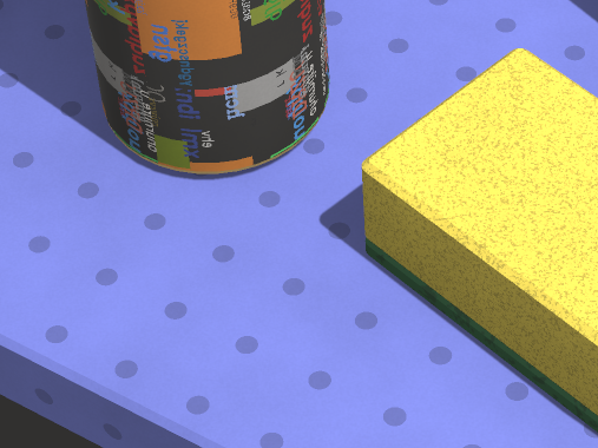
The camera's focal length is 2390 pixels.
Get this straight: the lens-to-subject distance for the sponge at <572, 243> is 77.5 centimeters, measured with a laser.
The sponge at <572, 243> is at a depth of 77.5 centimeters.
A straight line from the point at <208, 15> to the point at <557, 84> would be 12.2 centimeters long.
